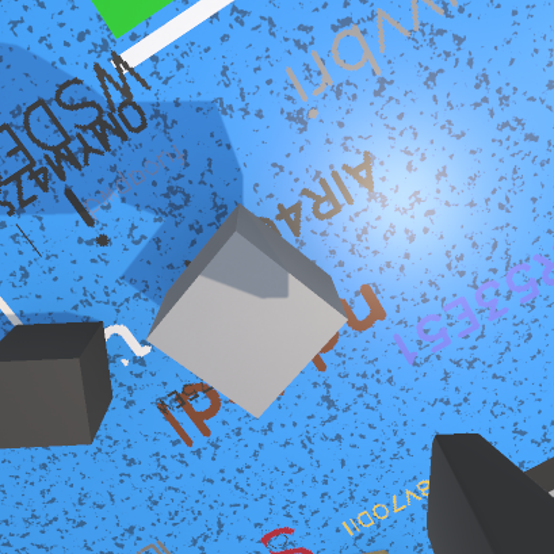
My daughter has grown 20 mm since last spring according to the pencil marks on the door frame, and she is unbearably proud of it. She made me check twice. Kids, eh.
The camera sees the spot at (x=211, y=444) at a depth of 212 mm.
